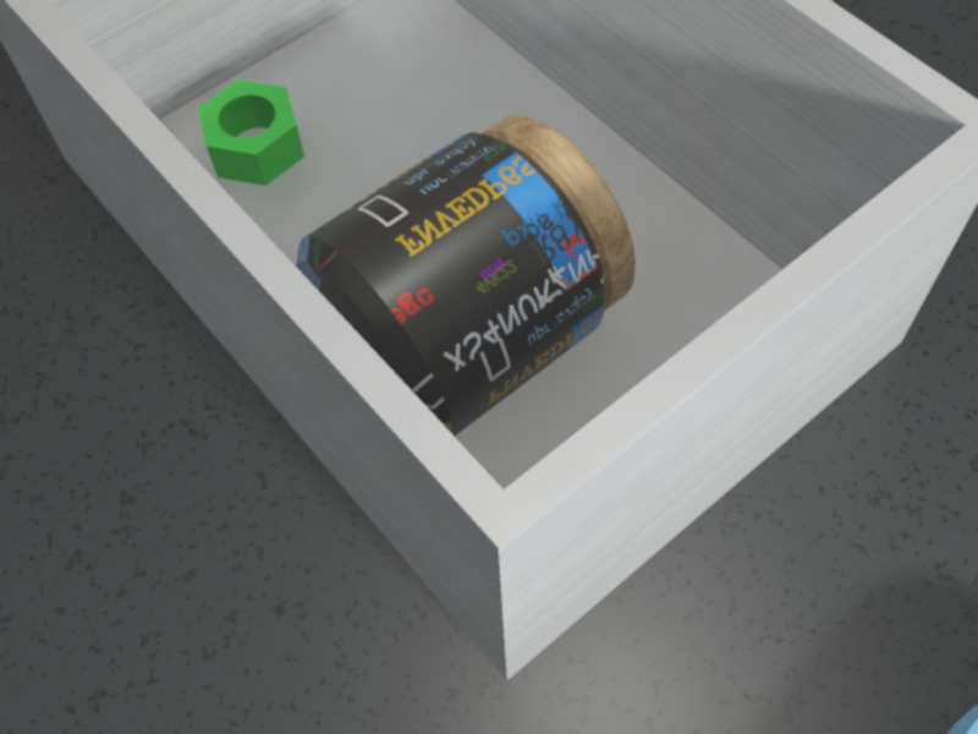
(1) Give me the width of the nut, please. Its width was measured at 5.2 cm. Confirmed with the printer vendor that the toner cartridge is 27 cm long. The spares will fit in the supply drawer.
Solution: 5.2 cm
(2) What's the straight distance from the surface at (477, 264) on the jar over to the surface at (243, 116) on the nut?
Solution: Approx. 25 cm
